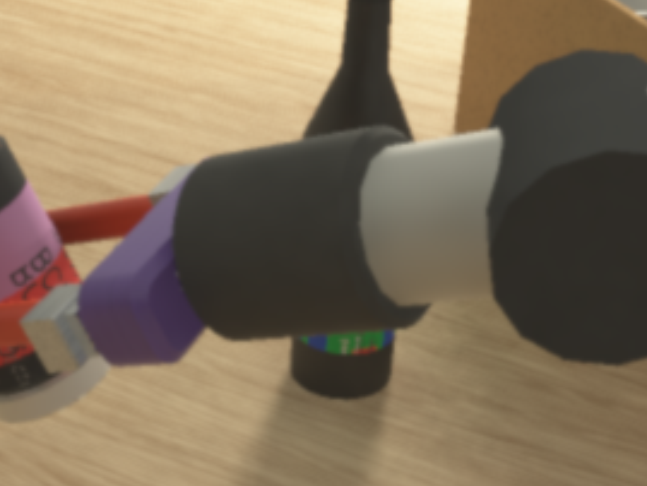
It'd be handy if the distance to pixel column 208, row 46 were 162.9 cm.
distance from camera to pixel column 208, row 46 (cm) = 149.6
